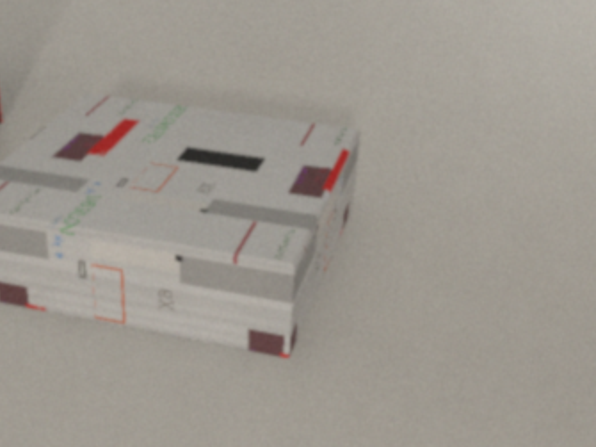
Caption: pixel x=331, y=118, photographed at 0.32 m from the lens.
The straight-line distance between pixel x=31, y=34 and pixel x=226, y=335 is 0.233 m.
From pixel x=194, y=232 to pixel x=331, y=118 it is 0.132 m.
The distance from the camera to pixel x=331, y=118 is 0.32 m.
